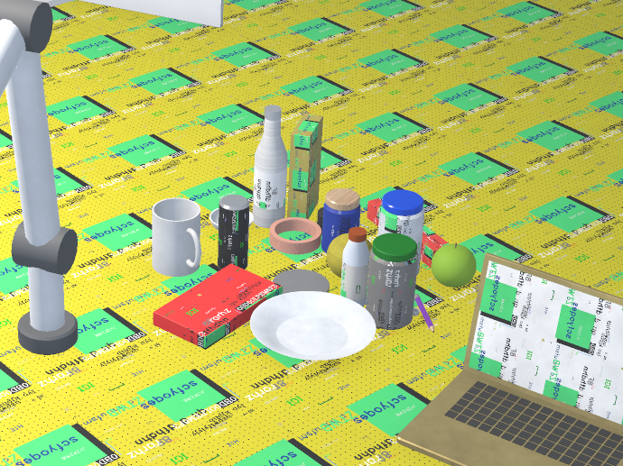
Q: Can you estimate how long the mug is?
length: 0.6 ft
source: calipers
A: 0.6 ft
